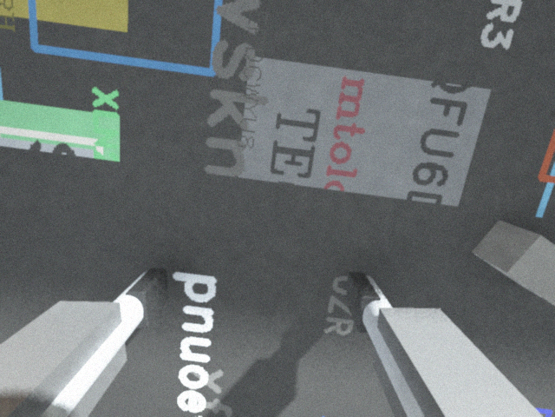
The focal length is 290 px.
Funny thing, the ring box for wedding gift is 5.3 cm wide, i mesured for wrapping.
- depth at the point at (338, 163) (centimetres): 14.4
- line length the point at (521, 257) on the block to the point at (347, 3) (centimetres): 13.7
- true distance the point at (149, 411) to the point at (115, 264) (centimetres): 10
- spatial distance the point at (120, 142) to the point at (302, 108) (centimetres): 9.2
